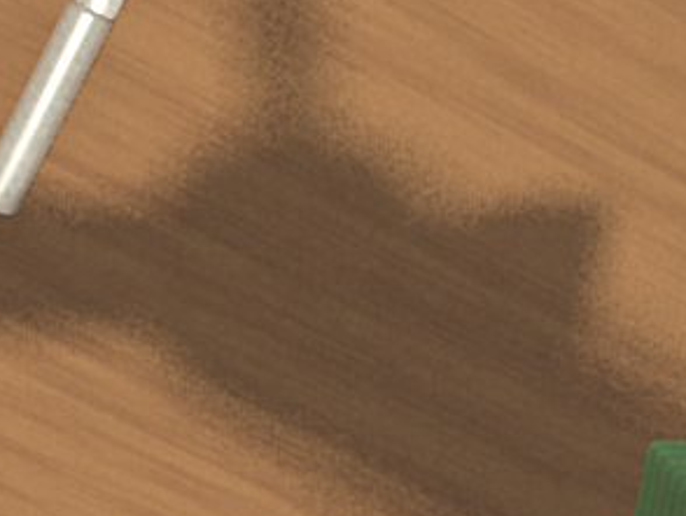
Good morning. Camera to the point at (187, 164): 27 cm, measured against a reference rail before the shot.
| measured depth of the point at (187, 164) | 27 cm |
